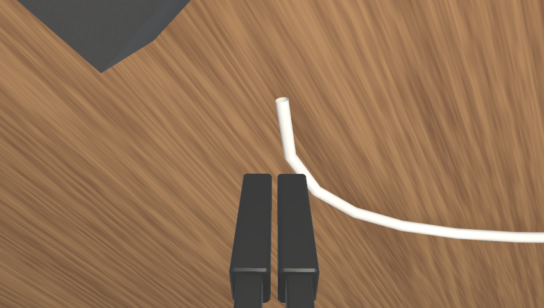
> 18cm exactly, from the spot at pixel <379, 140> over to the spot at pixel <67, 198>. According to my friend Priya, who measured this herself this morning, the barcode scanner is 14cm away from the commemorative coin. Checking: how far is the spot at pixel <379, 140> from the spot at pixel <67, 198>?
18cm.
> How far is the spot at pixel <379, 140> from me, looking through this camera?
Roughly 15cm.
